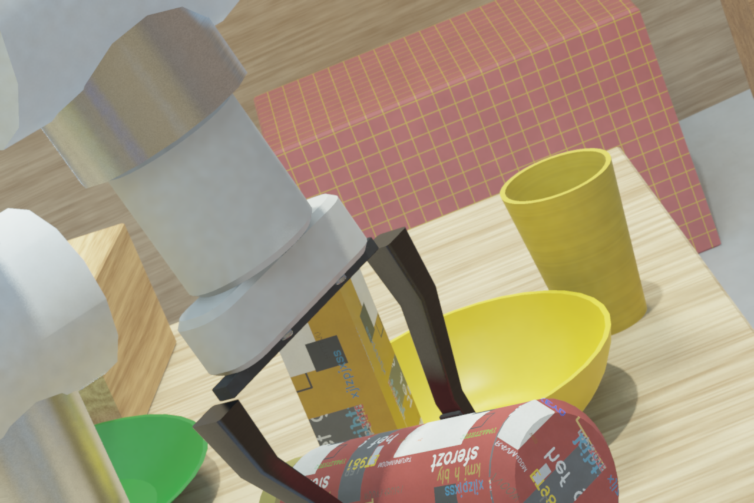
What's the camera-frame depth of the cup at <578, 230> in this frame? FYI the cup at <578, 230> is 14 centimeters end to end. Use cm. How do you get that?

True size = 14.0 cm, as given
Edge pixels: (546, 158), (630, 326)
Size in pixels = sqrt((630 - 546)^2 + (326 - 158)^2) = 188 px
Focal length: about 2450 px
Distance = focal length * true size / size in pixels = 2450 * 14.0 / 188 = 182.4 cm
